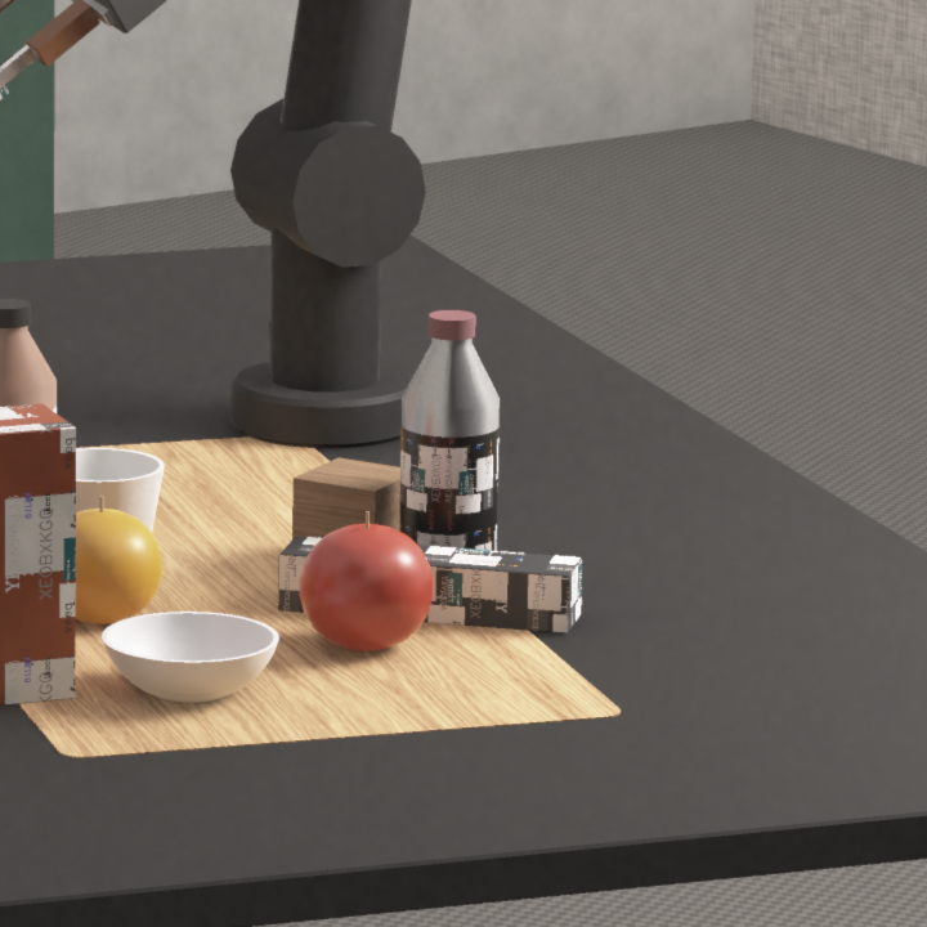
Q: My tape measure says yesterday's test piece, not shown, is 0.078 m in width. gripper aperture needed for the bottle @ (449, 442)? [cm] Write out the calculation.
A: Distance from the camera ≈ 379.6 cm
Edge pixels: (402, 429), (497, 431)
Size in the image = √((497 - 402)² + (431 - 429)²) = 95 px
Focal length ≈ 5900 px
Actual size = distance from the camera · size in the image / focal length = 379.6 · 95 / 5900 = 6.1 cm
